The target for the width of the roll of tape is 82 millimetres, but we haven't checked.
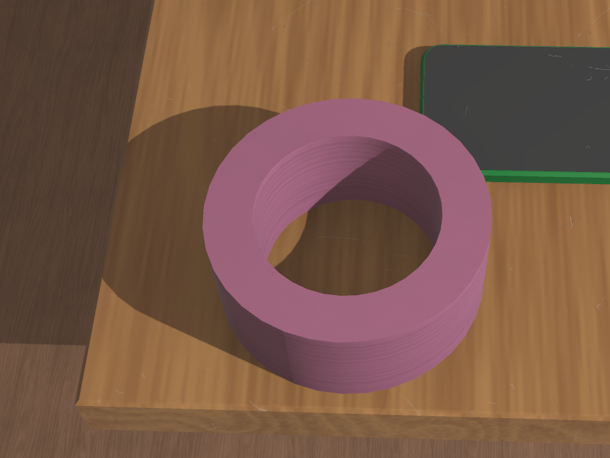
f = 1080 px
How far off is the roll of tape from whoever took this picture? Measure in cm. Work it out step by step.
Actual size ≈ 11.3 cm
Edges: (202, 227), (486, 263)
Size in the image = sqrt((486 - 202)^2 + (263 - 227)^2) = 286 px
Depth = focal length * actual size / size in the image = 1080 * 11.3 / 286 = 42.7 cm
